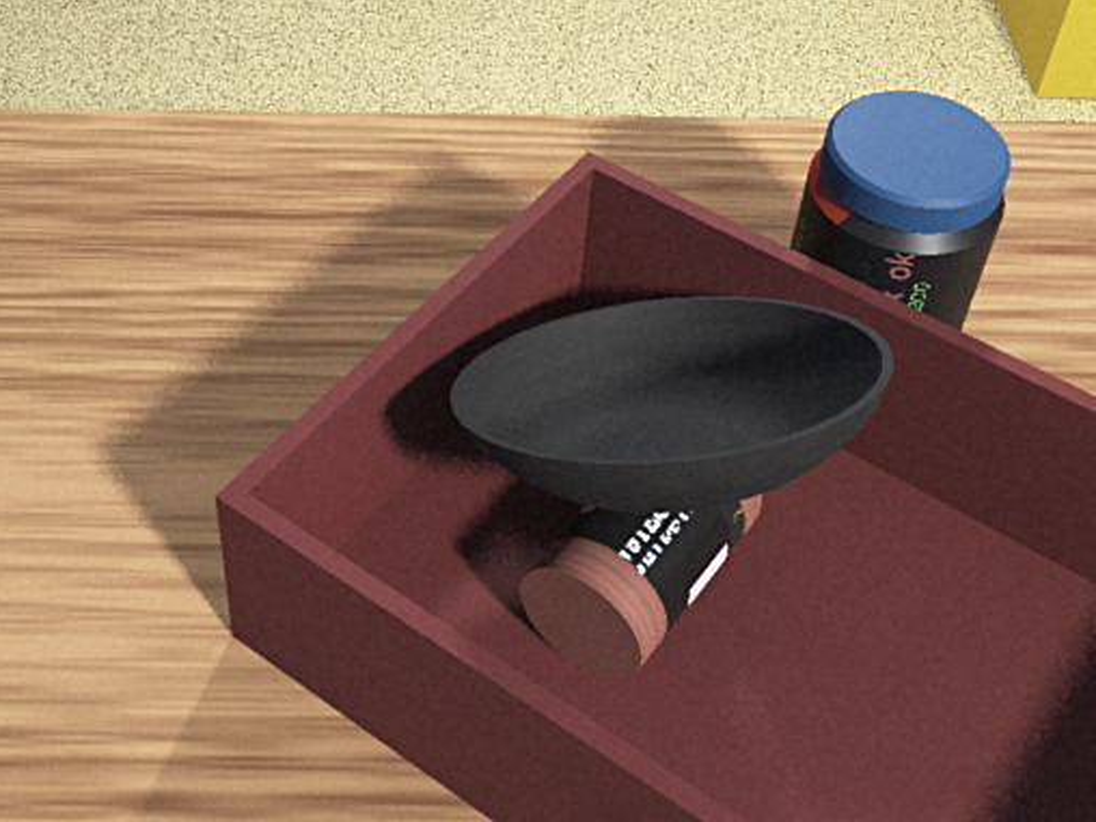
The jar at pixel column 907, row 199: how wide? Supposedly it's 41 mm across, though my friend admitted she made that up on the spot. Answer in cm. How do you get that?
Distance ≈ 56.1 cm
Edges: (811, 161), (997, 230)
Size in pixels = √((997 − 811)² + (230 − 161)²) = 198 px
Focal length ≈ 1630 px
Real size = distance × size in pixels / focal length = 56.1 × 198 / 1630 = 6.8 cm
